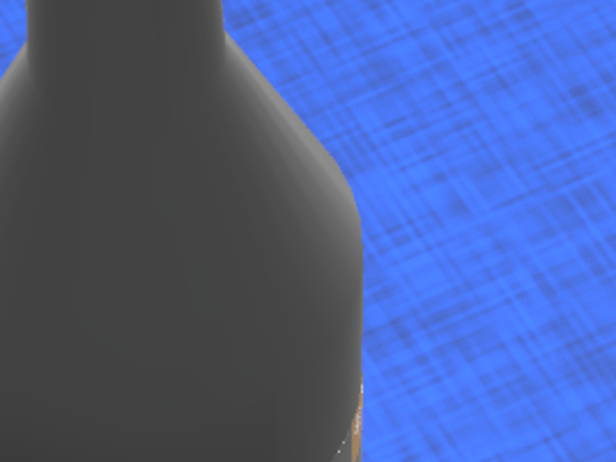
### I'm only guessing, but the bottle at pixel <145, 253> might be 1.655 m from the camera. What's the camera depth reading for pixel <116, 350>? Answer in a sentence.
Its depth is about 0.769 m.

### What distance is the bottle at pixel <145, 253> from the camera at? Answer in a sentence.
I'd estimate 0.76 m.

